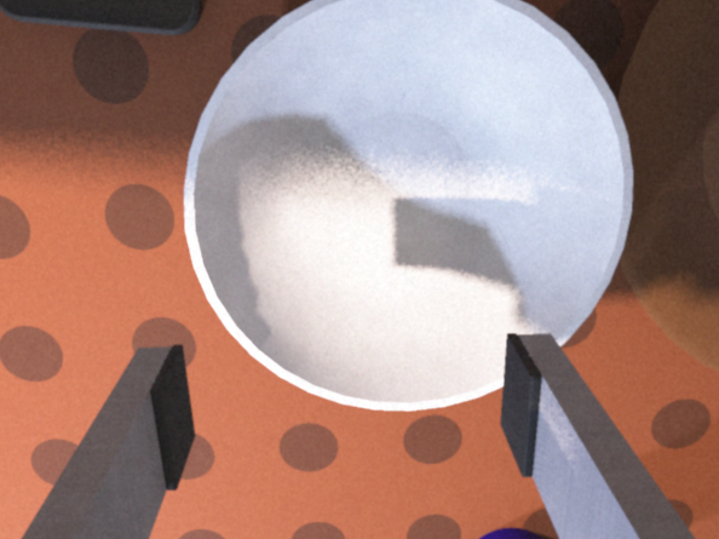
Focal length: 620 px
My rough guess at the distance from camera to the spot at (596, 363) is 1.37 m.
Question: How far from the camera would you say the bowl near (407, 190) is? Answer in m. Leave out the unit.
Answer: 0.24

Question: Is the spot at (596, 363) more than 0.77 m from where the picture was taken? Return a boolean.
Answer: False

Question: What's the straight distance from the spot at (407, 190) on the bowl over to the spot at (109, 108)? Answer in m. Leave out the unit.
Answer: 0.12

